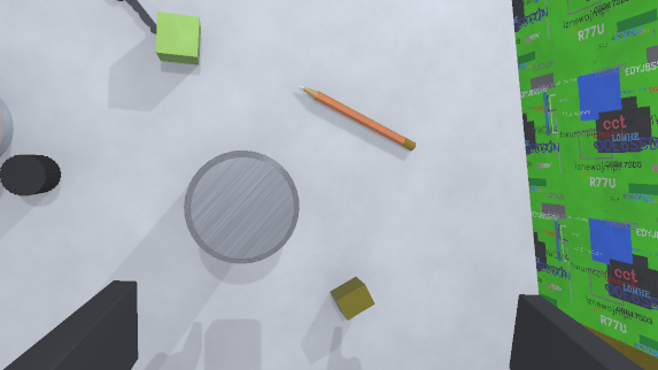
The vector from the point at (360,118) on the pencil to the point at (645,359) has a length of 168.4 centimeters.
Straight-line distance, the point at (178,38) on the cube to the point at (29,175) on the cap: 14.2 centimeters.
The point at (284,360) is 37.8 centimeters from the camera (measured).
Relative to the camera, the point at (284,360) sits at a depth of 37.8 centimeters.
